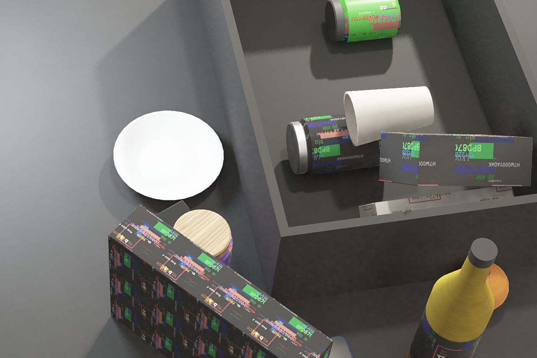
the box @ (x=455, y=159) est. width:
0.07m
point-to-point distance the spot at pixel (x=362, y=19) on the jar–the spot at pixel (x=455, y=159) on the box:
0.37m
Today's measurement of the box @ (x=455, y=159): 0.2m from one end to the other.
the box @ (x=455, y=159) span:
0.2m
